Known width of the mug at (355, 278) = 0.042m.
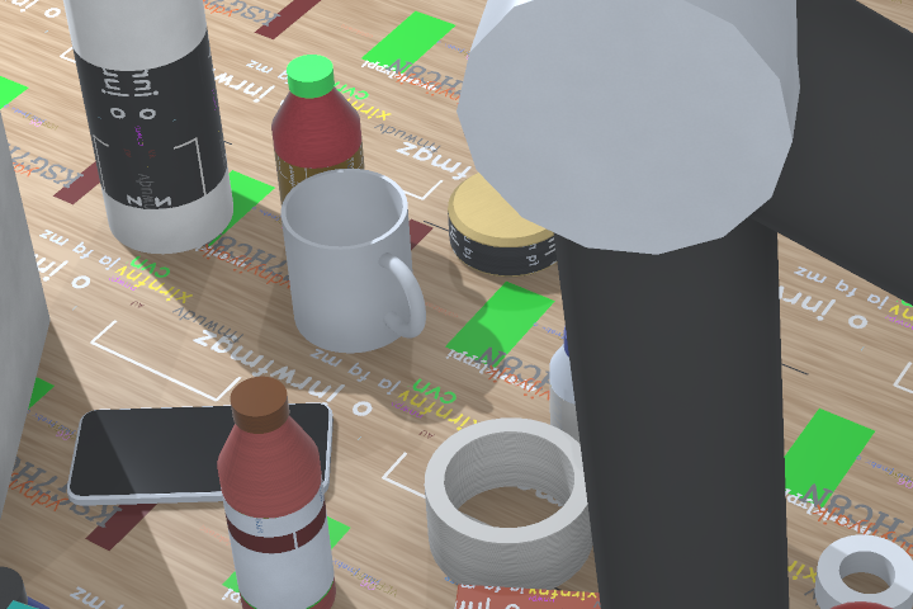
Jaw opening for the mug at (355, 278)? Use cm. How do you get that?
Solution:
Physical span = 4.2 cm (given)
No estimate is needed, so the answer is 4.2 cm.
